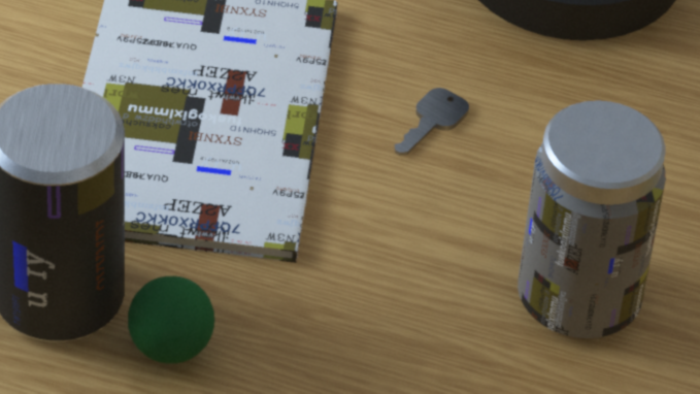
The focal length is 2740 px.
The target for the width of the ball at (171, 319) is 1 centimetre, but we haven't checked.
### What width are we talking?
It's about 4 centimetres across.

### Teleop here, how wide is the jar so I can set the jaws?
Close to 6 centimetres.

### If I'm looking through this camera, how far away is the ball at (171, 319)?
The camera is 132 centimetres from the ball at (171, 319).

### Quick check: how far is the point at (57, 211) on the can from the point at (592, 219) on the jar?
Close to 25 centimetres.

